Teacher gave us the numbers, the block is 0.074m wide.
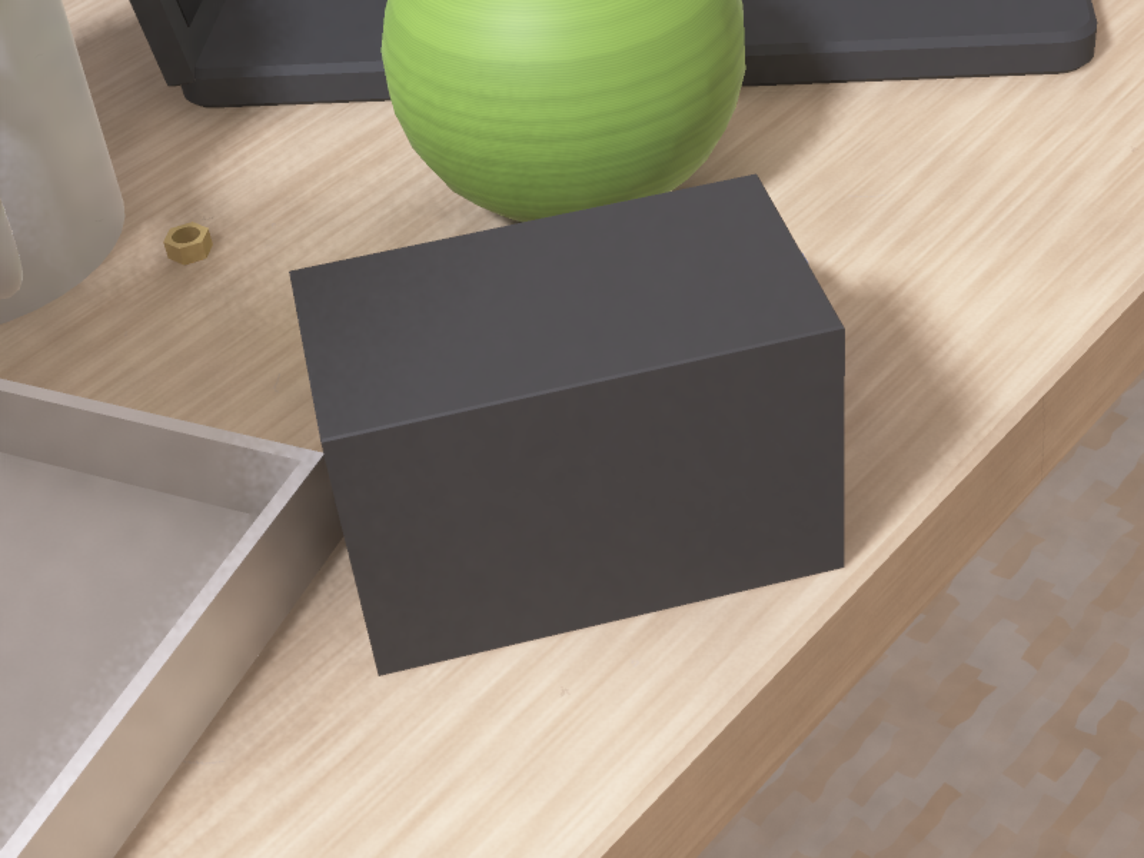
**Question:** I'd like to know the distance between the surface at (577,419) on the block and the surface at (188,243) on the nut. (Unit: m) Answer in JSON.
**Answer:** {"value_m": 0.139}

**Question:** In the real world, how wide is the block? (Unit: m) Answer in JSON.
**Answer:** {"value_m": 0.074}

